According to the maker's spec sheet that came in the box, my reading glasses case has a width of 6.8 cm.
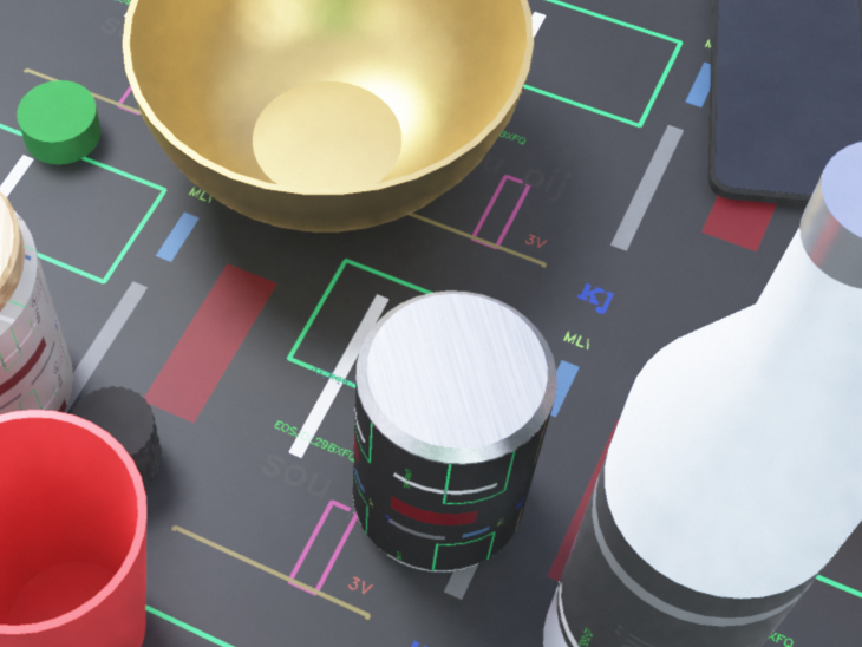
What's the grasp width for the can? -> Approximately 7.1 cm
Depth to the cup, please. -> Approximately 59.2 cm
